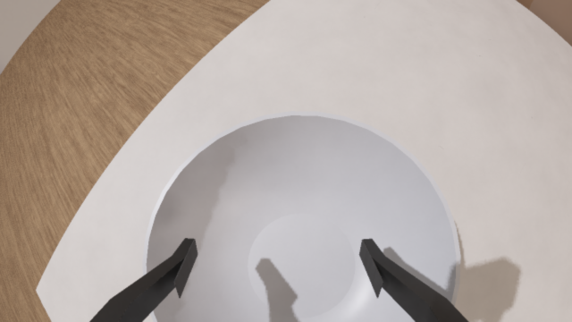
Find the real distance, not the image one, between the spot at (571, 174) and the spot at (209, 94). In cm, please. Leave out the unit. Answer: 40.1
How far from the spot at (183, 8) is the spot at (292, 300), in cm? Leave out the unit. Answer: 191
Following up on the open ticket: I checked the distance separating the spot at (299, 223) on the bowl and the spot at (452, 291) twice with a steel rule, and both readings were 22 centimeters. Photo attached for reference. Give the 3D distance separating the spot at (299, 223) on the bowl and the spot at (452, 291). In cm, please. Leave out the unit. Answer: 22
